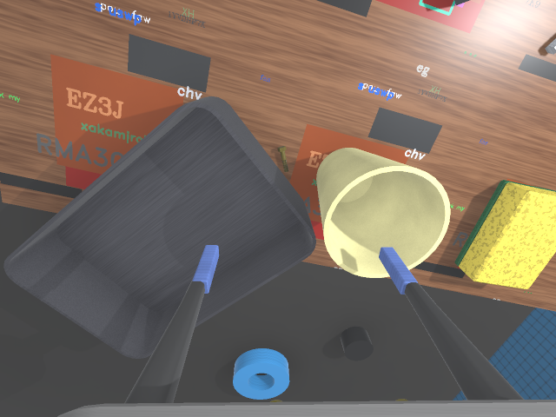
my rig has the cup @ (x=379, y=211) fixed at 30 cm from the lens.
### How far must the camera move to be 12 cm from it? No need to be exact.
That would be 18 cm.

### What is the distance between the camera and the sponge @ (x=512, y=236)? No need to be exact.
The depth is 33 cm.

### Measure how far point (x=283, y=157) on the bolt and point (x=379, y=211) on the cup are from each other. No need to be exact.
I get 12 cm.

